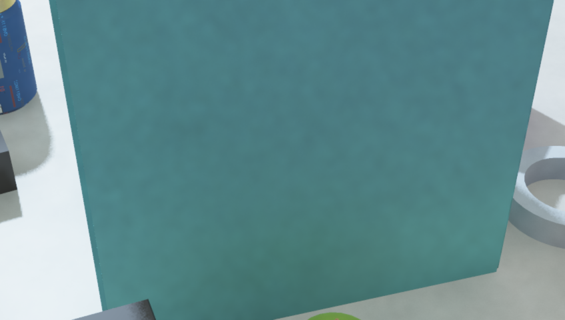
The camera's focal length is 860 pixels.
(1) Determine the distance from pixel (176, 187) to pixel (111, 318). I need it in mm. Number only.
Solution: 175
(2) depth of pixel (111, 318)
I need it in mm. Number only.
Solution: 371
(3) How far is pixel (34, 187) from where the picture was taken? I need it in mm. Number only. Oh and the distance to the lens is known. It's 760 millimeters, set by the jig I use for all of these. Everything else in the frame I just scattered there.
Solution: 760
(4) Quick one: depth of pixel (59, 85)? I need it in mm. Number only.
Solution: 897
